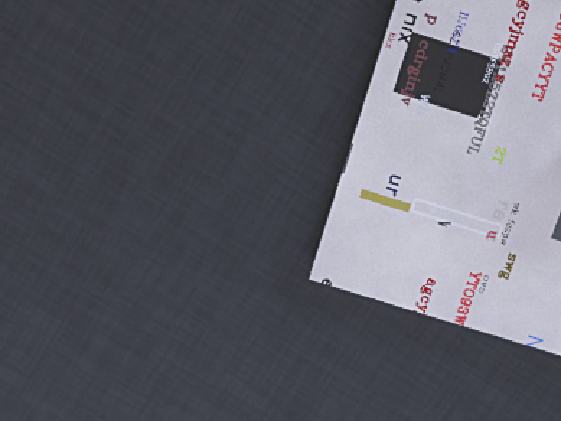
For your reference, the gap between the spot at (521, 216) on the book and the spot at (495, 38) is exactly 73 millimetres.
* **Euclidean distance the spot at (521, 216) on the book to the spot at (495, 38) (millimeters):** 73
